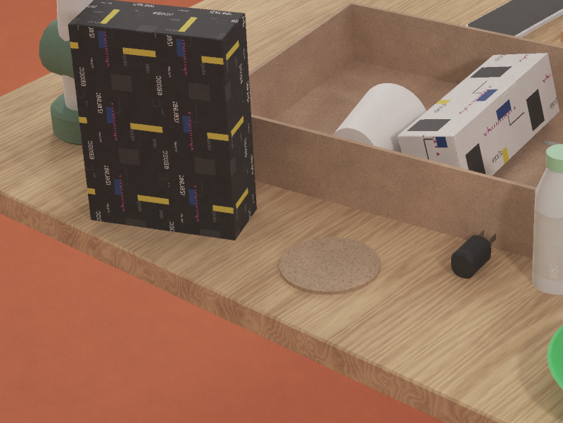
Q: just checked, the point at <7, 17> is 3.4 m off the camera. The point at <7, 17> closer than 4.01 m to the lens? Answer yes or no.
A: Yes
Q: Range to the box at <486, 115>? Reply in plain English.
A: The depth of the box at <486, 115> is 1.37 m.
